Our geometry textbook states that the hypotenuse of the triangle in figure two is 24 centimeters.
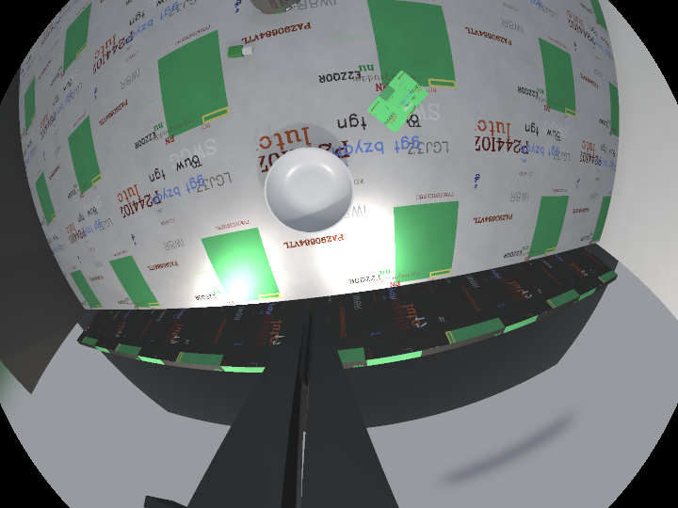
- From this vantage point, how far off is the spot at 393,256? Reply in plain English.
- I'd say 40.6 centimeters.
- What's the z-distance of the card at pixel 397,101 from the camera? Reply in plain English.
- It's about 27.4 centimeters away.
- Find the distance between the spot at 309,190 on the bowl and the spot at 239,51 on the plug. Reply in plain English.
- Estimated: 24.5 centimeters.
